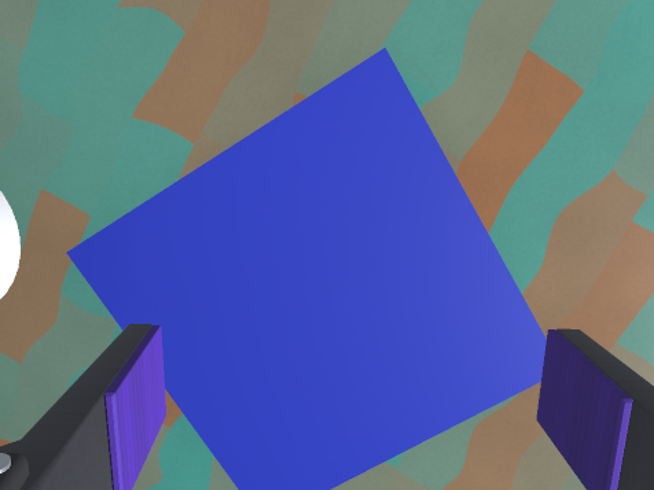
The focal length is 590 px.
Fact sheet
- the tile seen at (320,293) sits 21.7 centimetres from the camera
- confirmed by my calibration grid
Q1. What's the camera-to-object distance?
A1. 21.7 centimetres

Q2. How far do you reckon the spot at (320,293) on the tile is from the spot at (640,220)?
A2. 11.8 centimetres

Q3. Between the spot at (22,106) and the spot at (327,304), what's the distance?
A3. 13 centimetres

